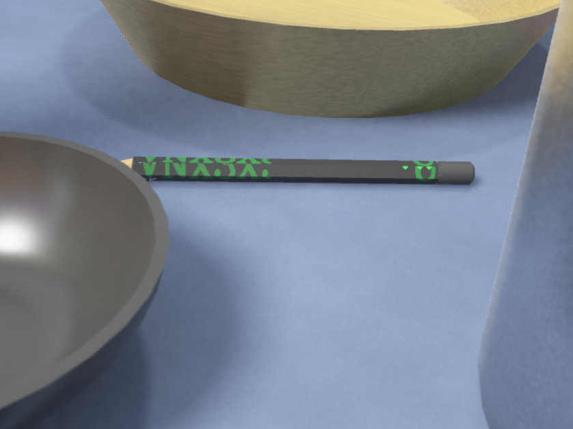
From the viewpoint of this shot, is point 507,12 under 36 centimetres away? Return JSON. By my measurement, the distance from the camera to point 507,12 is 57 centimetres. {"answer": false}
